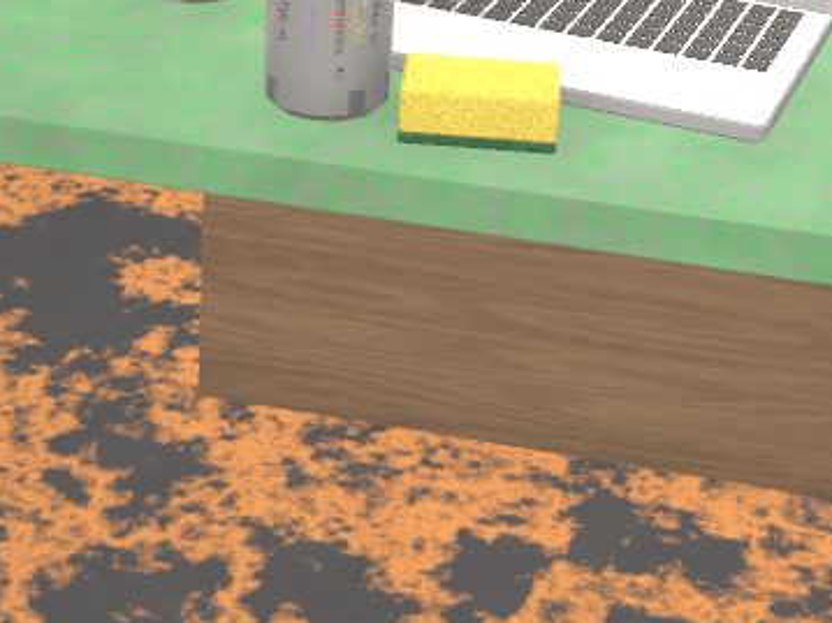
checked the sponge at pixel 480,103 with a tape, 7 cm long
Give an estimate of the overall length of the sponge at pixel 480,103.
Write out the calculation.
Real size ≈ 7.0 cm (from the question)
No estimate is needed, so the answer is 7.0 cm.
